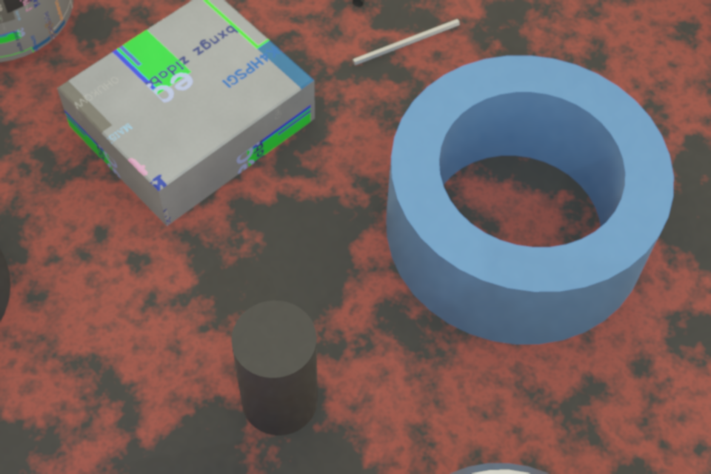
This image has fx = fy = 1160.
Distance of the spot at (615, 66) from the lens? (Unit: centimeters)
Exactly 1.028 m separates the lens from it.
102.8 cm
